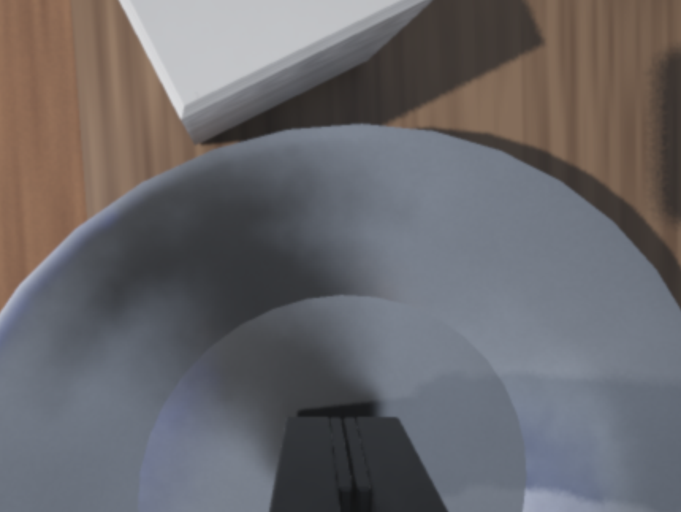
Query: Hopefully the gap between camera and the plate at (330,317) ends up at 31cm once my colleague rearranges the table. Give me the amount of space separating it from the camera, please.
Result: ~11.1cm.
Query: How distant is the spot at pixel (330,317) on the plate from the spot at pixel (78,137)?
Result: ~6.3cm.
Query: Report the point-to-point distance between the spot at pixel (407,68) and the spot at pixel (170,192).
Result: ~5.8cm.
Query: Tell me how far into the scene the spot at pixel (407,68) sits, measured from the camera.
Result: ~11.3cm.
